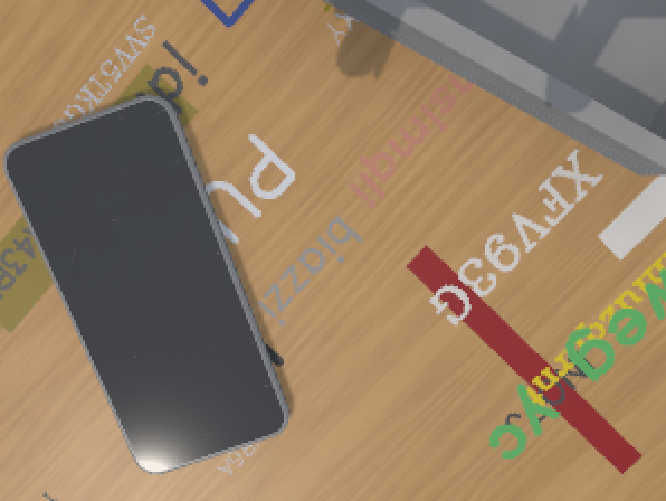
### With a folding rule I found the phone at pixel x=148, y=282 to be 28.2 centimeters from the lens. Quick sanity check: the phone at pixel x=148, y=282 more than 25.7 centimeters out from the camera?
Yes.

